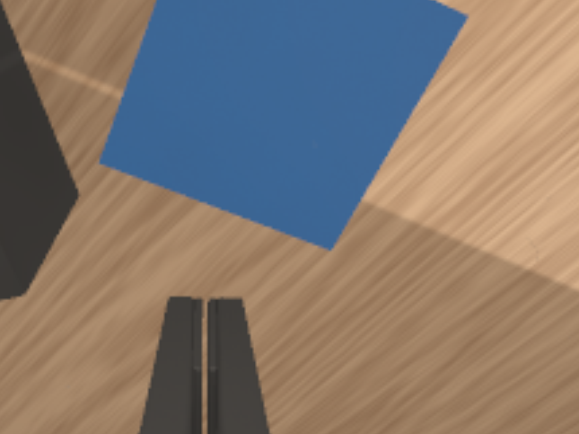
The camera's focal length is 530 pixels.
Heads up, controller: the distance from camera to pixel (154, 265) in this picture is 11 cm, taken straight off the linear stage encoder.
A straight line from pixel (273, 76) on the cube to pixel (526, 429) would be 12 cm long.
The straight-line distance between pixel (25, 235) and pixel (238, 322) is 3 cm.
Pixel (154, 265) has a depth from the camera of 11 cm.
